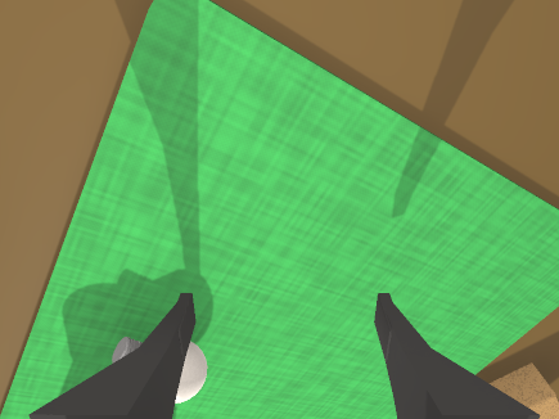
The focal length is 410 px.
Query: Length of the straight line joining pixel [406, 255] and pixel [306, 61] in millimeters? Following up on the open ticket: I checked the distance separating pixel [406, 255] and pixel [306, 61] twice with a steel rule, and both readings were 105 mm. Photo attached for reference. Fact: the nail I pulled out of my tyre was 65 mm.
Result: 105 mm
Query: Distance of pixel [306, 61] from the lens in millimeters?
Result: 136 mm
